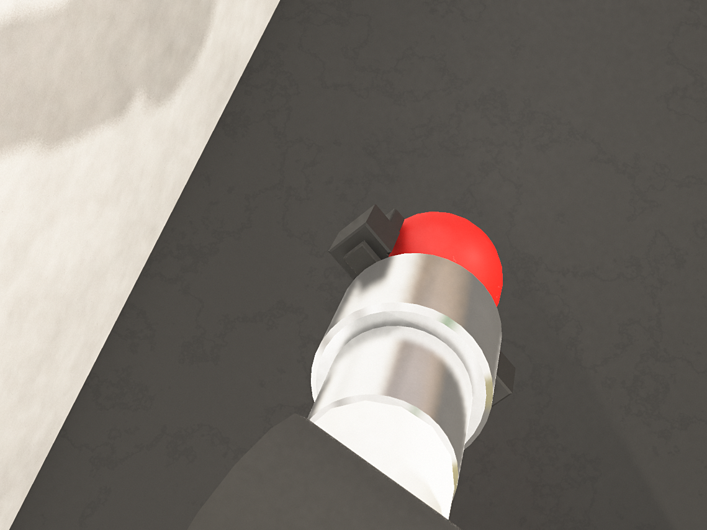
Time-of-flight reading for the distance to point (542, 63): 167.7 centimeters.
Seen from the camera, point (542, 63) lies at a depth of 167.7 centimeters.
